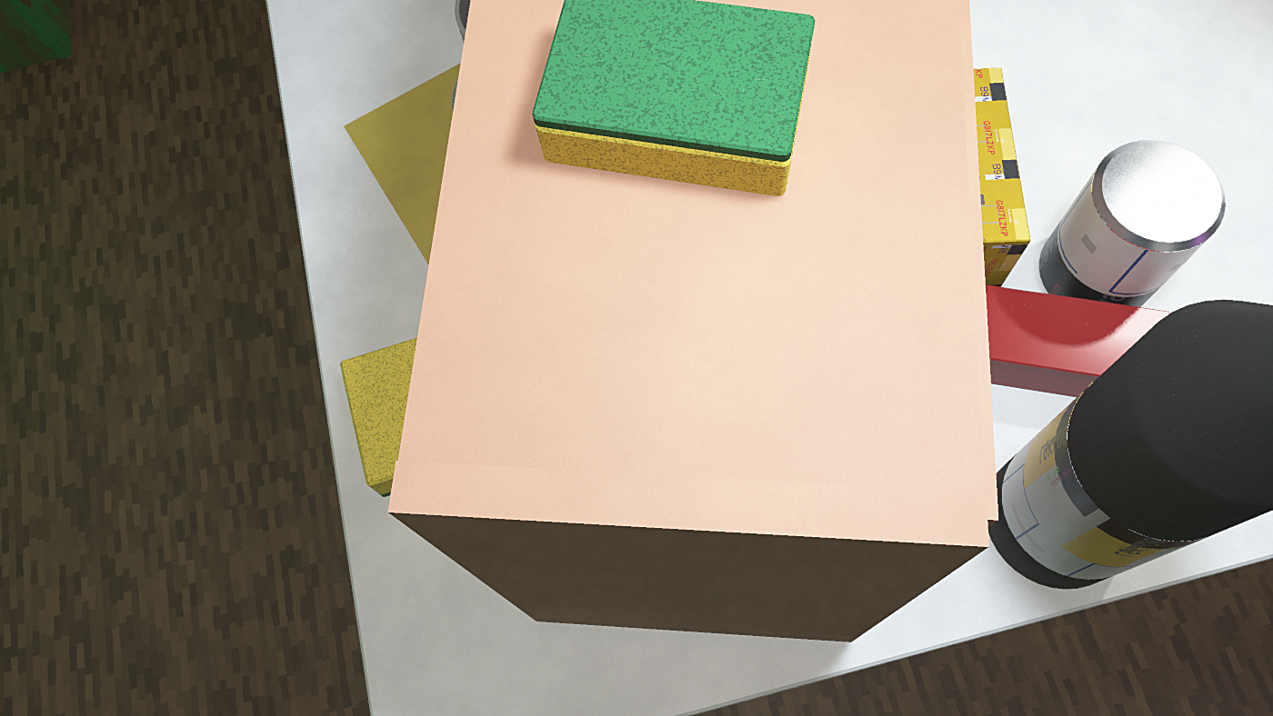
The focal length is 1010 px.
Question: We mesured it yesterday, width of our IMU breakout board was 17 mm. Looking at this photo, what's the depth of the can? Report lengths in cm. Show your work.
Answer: Real span ~ 7.0 cm
Endpoints: (1078, 193), (1182, 264)
Span in pixels = sqrt((1182 - 1078)**2 + (264 - 193)**2) = 126 px
Depth = focal length * real span / span in pixels = 1010 * 7.0 / 126 = 56.1 cm
